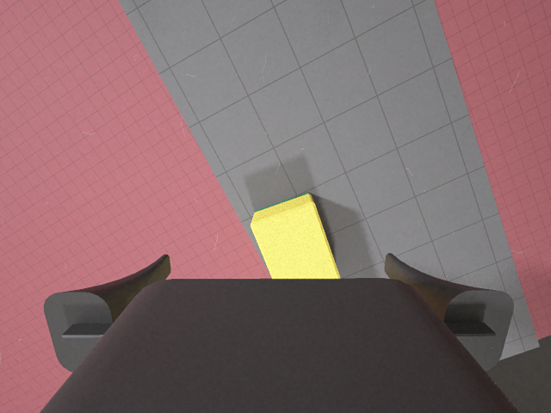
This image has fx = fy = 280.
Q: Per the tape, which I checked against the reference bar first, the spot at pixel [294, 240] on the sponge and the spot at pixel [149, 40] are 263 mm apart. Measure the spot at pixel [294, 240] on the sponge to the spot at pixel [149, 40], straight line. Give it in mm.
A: According to the information above, 263 mm.
